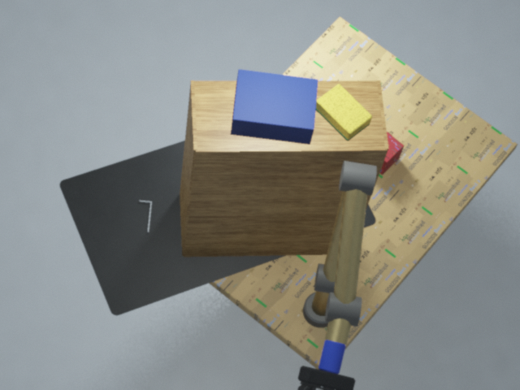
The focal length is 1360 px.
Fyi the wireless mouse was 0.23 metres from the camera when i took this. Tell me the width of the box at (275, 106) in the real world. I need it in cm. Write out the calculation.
Depth ≈ 277.1 cm
Edge pixels: (234, 101), (314, 111)
Apparent size = √((314 − 234)² + (111 − 101)²) = 81 px
Physical size = depth × apparent size / focal length = 277.1 × 81 / 1360 = 16.5 cm
